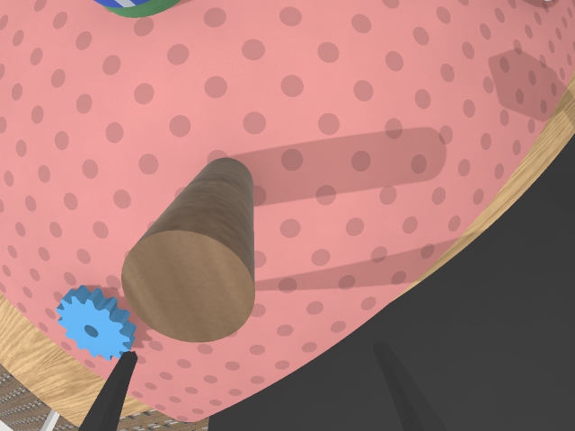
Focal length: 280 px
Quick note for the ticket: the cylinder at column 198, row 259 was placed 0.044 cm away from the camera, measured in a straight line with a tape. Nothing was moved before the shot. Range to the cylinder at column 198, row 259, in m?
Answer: That 0.044 cm doesn't fit this picture. I'd estimate 0.044m.
